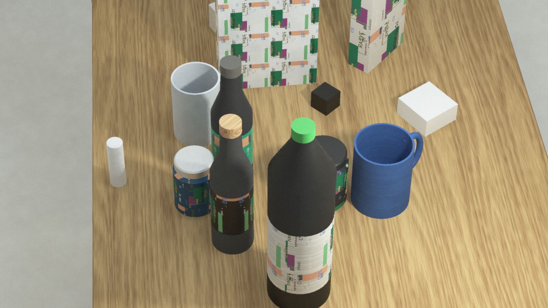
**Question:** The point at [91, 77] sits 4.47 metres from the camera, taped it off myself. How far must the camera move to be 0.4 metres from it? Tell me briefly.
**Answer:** It works out to 4.07 metres.

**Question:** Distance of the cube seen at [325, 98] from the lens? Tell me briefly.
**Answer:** It's 2.89 metres away.

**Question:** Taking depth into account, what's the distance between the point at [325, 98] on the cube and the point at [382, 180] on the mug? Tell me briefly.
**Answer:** I get 0.31 metres.

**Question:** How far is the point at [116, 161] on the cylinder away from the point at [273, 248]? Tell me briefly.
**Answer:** Straight line: 0.41 metres.

